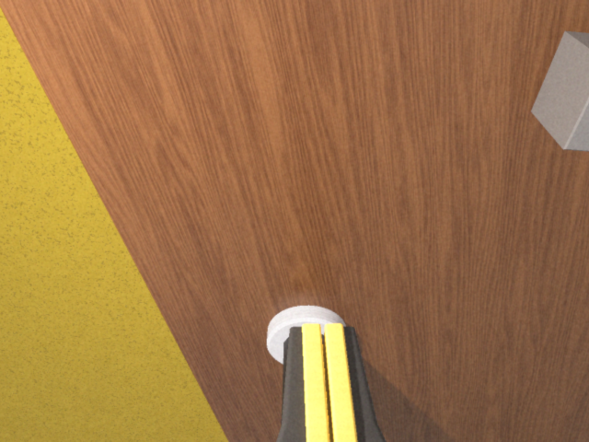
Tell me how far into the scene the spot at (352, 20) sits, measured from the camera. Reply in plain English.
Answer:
The spot at (352, 20) has a depth from the camera of 351 mm.
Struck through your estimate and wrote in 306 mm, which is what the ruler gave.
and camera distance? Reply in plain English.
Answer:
The spot at (352, 20) sits 306 mm from the camera.
